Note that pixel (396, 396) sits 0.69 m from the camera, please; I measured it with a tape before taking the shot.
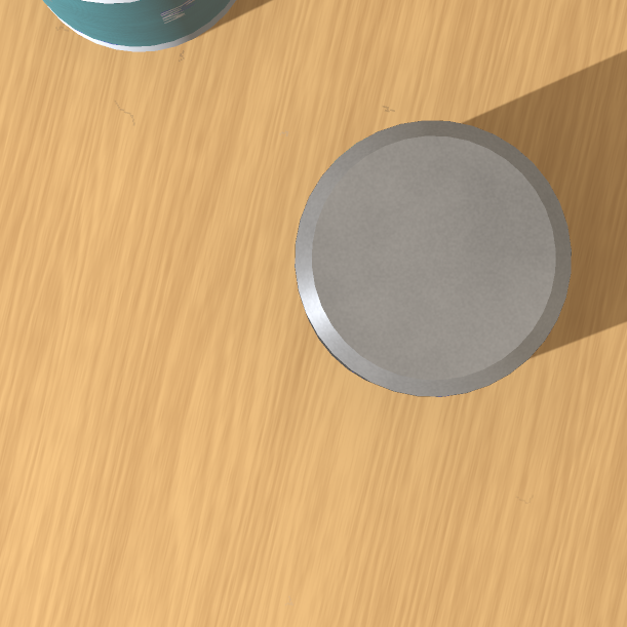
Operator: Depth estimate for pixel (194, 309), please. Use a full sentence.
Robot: Along the camera's viewing axis, pixel (194, 309) is 0.69 m out.
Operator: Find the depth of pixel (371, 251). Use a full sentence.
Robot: Seen from the camera, pixel (371, 251) lies at a depth of 0.593 m.
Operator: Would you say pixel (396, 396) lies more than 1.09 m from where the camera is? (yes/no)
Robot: no
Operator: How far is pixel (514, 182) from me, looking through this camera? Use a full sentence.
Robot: In camera coordinates, pixel (514, 182) has a depth of 0.593 m.
